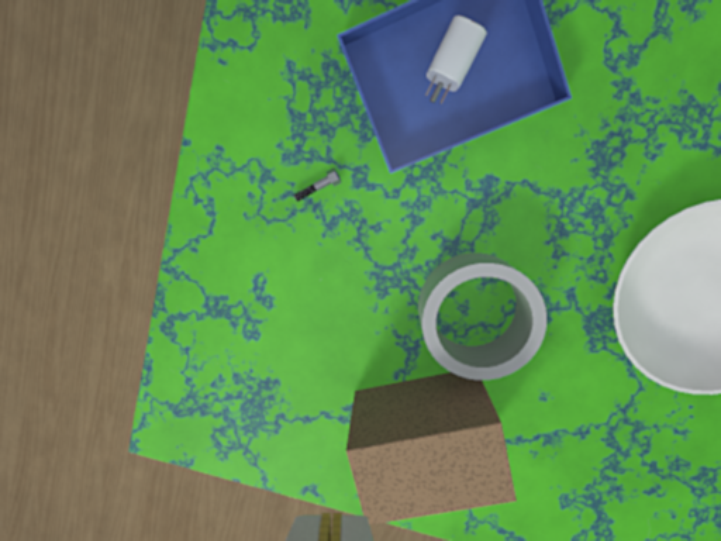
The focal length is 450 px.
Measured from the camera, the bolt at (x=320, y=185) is 37.8 centimeters away.
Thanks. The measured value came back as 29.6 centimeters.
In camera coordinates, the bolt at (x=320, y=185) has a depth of 29.6 centimeters.
